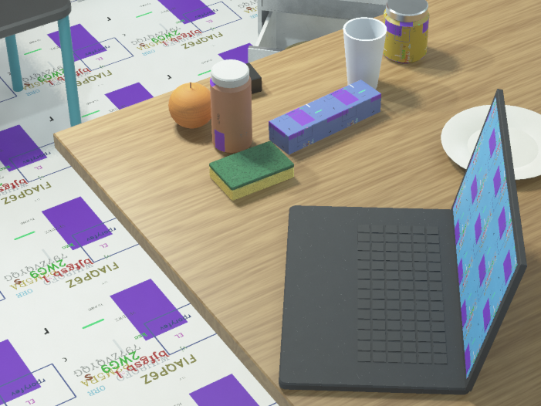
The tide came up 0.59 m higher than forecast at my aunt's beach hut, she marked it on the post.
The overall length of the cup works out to 0.1 m.
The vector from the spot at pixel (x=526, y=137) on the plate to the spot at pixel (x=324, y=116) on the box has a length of 0.31 m.
